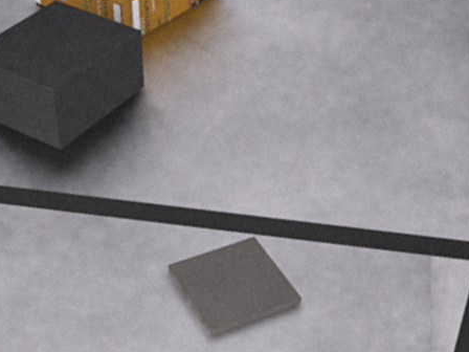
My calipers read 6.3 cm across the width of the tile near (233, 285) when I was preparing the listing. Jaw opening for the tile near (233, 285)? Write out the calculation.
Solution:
Real size ≈ 6.3 cm (given)
Answer: 6.3 cm
